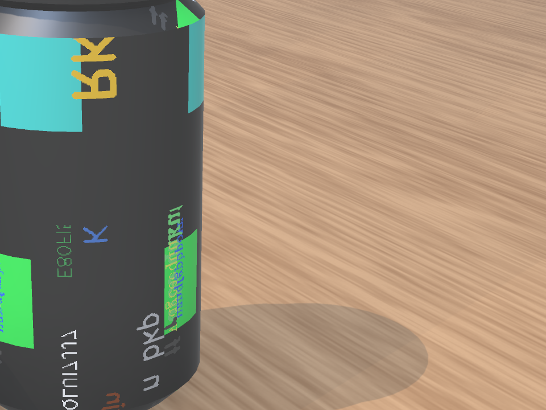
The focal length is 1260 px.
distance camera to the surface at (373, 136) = 56 centimetres
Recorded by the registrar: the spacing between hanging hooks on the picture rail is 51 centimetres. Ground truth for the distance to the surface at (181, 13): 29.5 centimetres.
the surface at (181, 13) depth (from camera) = 29.5 centimetres
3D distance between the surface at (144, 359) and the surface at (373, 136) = 27 centimetres
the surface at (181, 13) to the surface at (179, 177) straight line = 3.9 centimetres
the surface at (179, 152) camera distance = 30.2 centimetres
